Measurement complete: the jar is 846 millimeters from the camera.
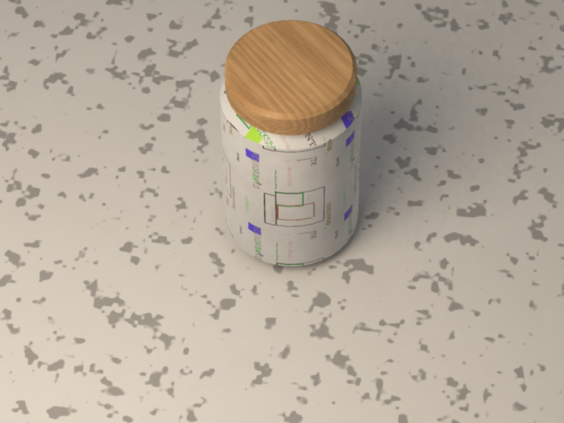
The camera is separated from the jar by 846 millimeters.
